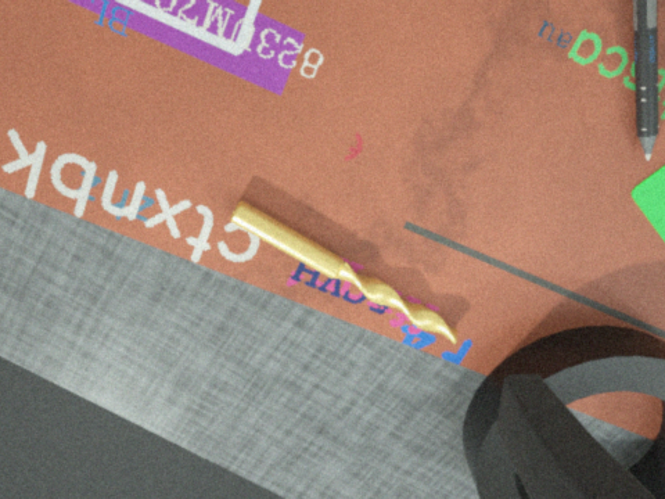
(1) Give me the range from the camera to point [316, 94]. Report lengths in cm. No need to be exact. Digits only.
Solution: 20
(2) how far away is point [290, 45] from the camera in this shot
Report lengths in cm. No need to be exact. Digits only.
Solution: 20
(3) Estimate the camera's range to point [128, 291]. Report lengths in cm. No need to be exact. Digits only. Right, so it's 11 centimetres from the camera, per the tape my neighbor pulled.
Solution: 11
